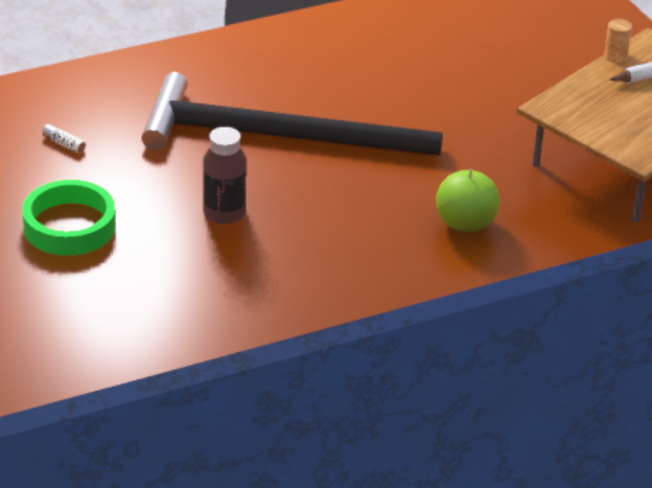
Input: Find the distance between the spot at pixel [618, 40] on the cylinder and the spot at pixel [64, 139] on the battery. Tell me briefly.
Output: 59 centimeters
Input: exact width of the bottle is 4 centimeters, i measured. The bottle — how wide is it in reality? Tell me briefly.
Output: 4 centimeters wide.
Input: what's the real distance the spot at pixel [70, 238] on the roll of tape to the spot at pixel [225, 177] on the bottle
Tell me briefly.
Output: 16 centimeters
